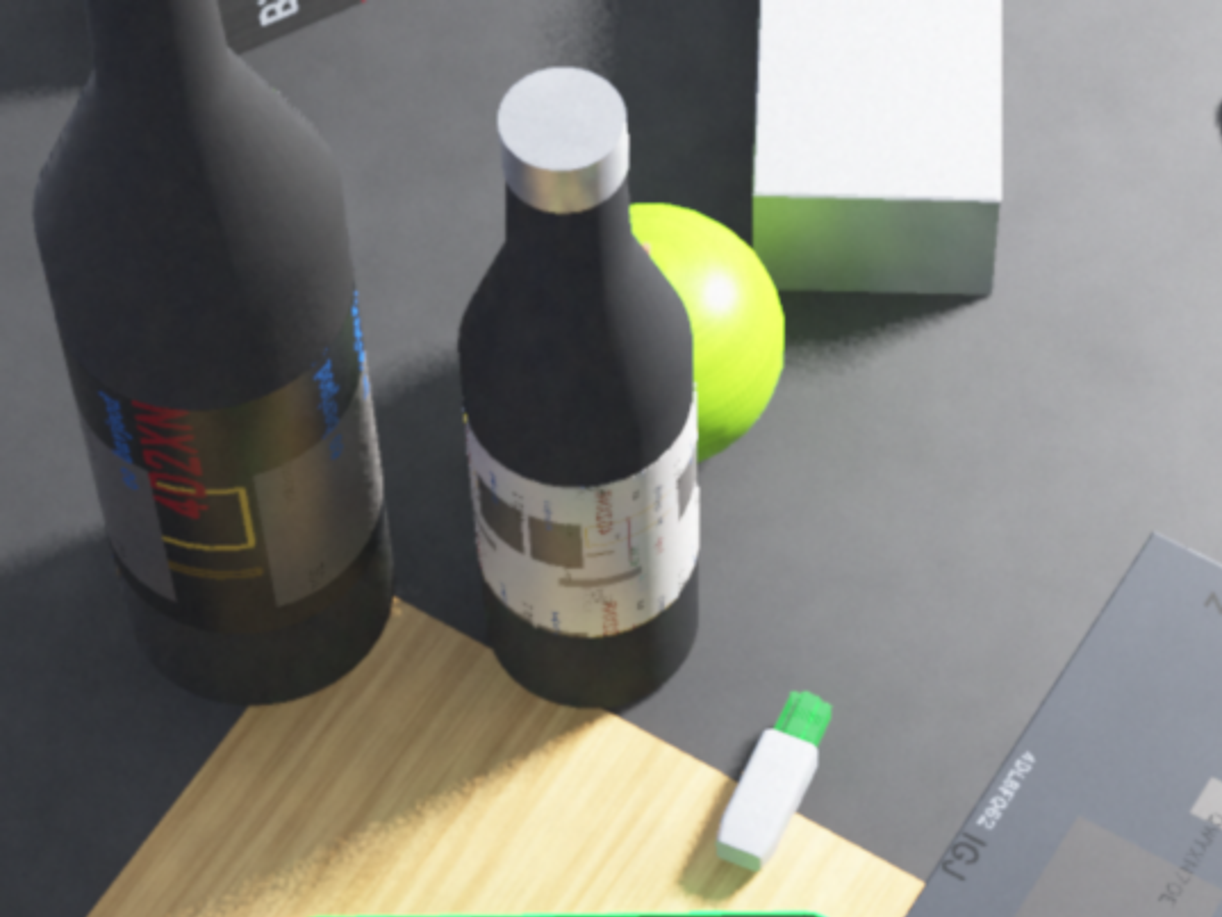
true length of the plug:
5.3 cm
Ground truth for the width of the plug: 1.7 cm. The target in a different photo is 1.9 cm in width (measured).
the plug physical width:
1.7 cm
